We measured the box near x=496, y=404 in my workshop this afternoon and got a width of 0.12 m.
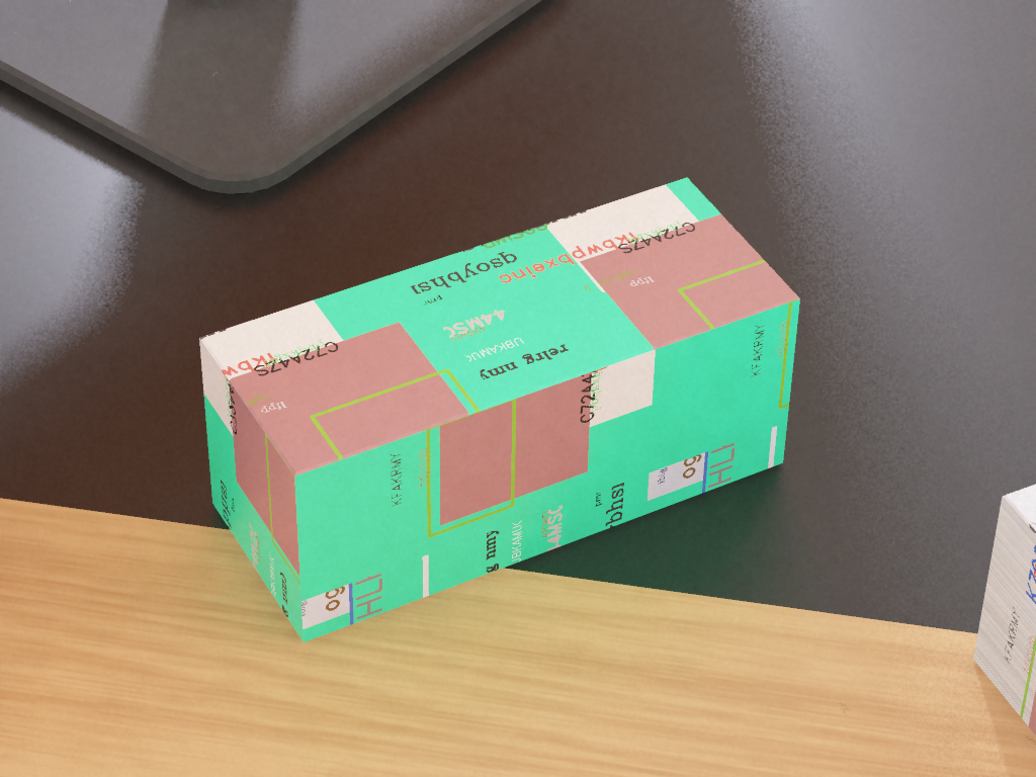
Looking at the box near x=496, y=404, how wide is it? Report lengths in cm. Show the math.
Physical span = 12.0 cm (given)
No estimate is needed, so the answer is 12.0 cm.
